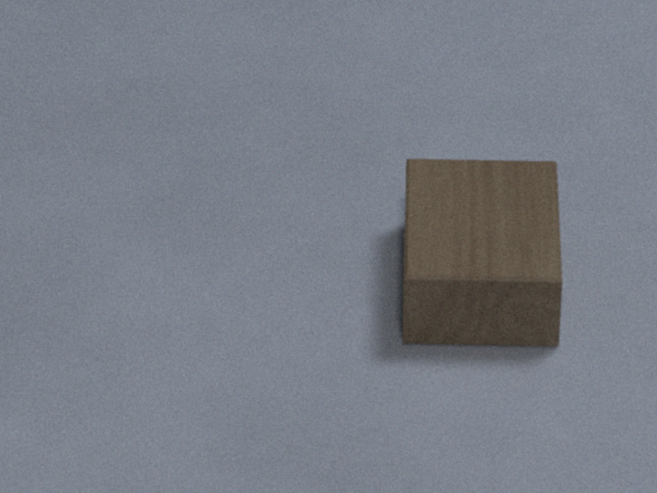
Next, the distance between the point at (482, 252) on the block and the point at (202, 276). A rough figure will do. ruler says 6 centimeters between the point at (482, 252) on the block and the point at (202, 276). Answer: 6 centimeters.
